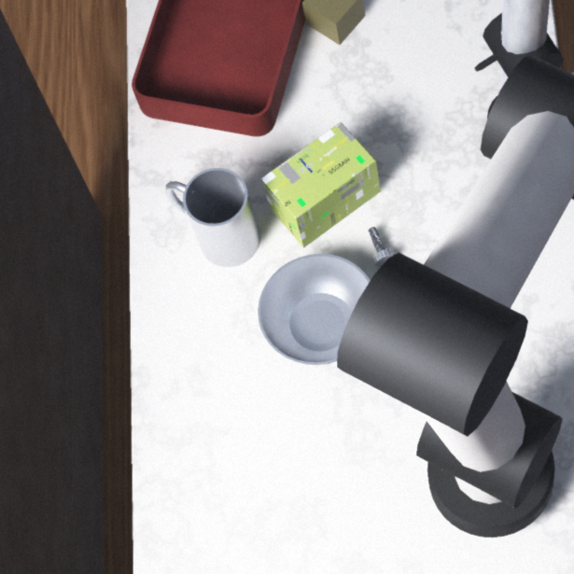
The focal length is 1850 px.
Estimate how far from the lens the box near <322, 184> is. 204 cm
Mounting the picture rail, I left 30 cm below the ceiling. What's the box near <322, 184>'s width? 12 cm
